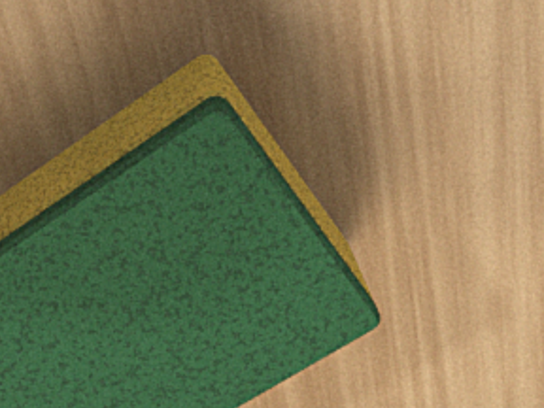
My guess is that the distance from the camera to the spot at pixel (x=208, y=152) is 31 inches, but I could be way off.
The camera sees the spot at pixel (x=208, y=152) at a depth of 6 inches.
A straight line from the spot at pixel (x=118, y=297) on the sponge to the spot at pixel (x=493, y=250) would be 4 inches long.
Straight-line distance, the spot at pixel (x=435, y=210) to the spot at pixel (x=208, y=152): 3 inches.
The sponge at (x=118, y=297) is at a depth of 7 inches.
